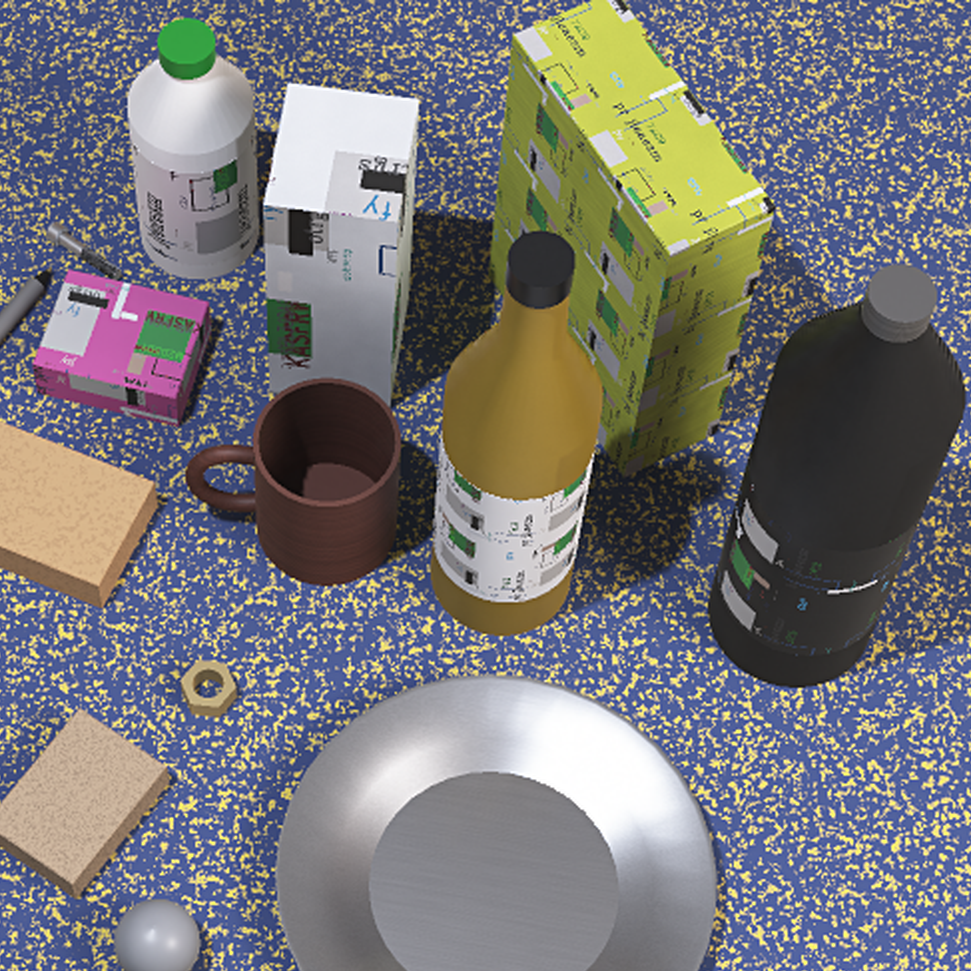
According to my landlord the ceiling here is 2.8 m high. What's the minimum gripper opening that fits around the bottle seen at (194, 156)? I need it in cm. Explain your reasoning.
Distance from the camera ≈ 144.4 cm
Opposite edges: (131, 151), (255, 146)
Apparent size = √((255 - 131)² + (151 - 146)²) = 124 px
Focal length ≈ 2670 px
Physical size = distance from the camera · apparent size / focal length = 144.4 · 124 / 2670 = 6.7 cm
